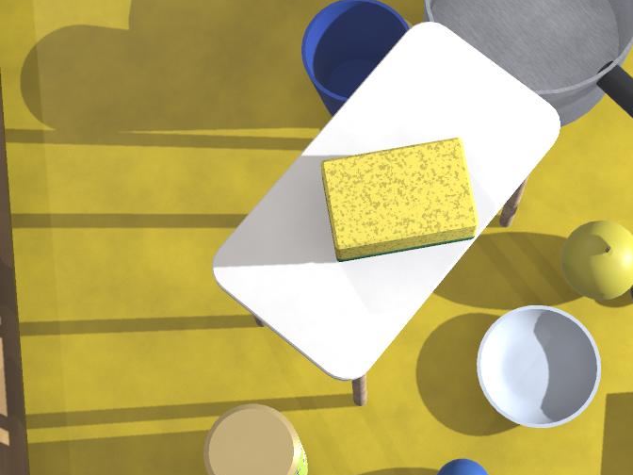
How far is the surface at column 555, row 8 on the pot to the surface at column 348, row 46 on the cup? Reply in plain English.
The surface at column 555, row 8 on the pot and the surface at column 348, row 46 on the cup are 0.178 metres apart.
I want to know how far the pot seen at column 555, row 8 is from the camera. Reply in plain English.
The distance between the lens and the pot seen at column 555, row 8 is 1.146 metres.
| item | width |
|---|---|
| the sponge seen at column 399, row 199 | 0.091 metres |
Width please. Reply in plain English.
Measured across, the sponge seen at column 399, row 199 comes to 0.091 metres.
